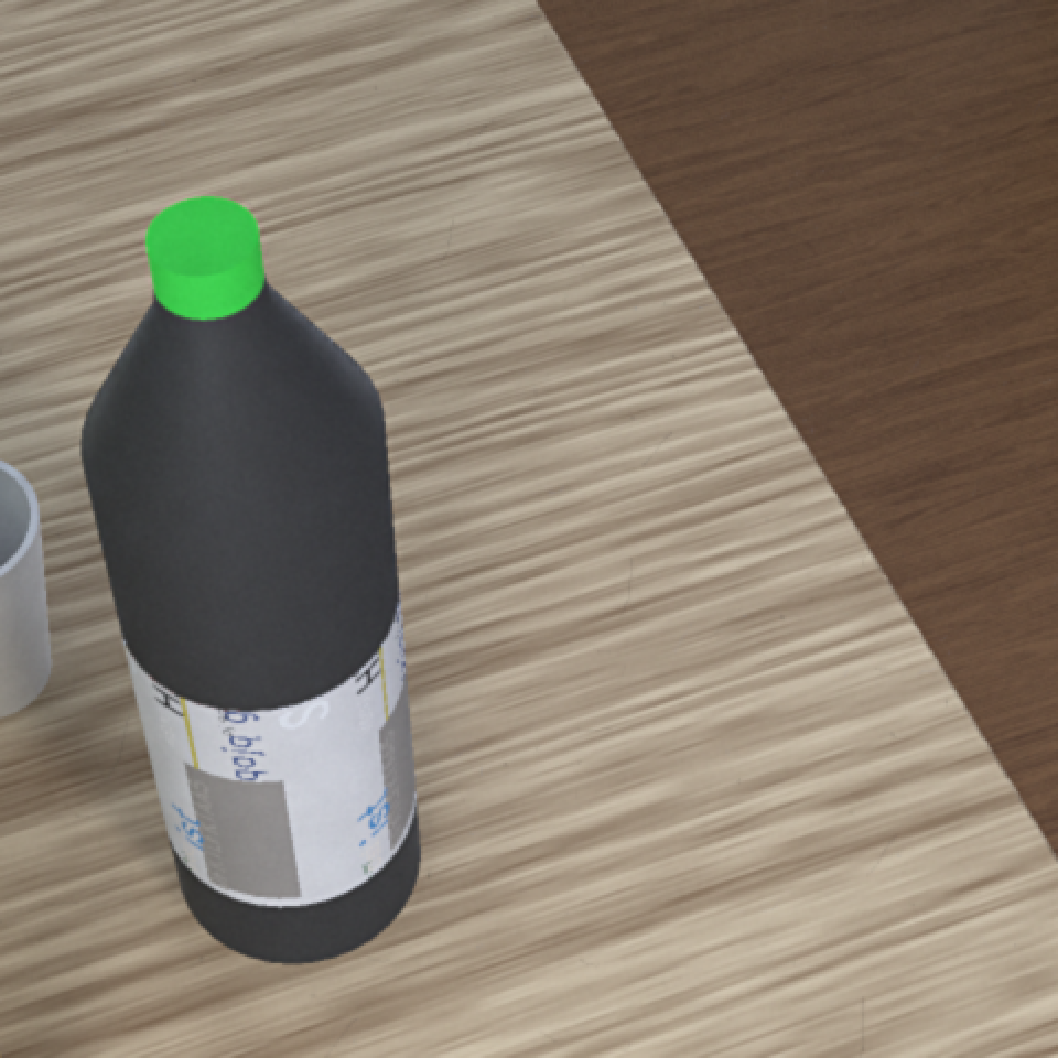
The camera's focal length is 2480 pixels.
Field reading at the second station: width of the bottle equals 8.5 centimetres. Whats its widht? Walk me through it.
True size ≈ 8.5 cm (your figure)
There's nothing to calculate: the width is 8.5 cm.
